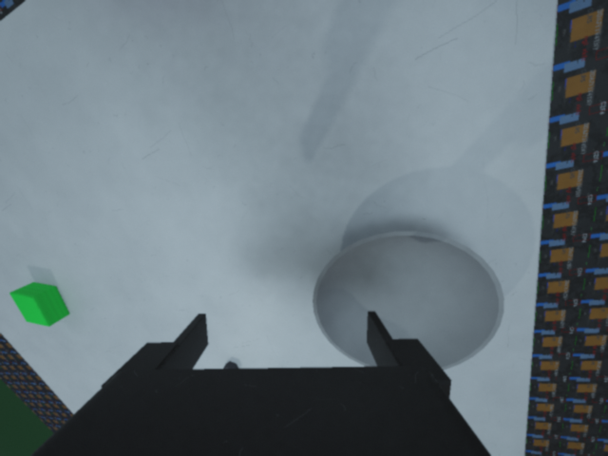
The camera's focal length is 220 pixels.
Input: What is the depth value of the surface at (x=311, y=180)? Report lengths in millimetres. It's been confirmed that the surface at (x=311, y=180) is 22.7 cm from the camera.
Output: 227
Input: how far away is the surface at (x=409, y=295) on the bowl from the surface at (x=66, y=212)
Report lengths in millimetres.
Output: 481
